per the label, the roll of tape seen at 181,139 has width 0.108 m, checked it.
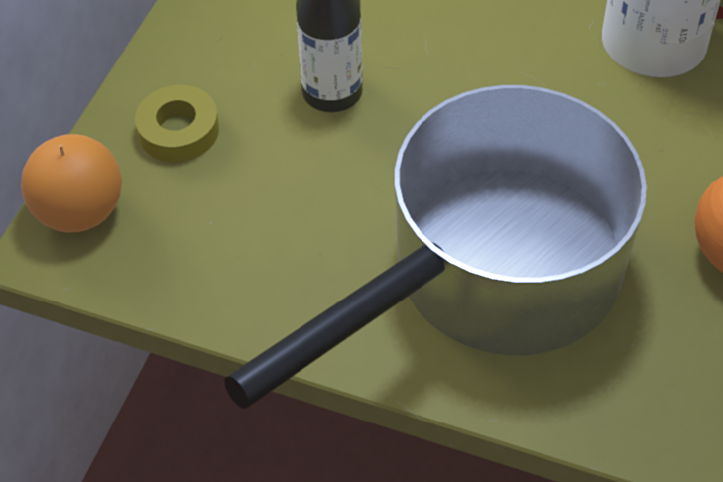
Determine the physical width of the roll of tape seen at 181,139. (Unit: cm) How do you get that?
Actual span ≈ 10.8 cm, as given
There's nothing to calculate: the width is 10.8 cm.
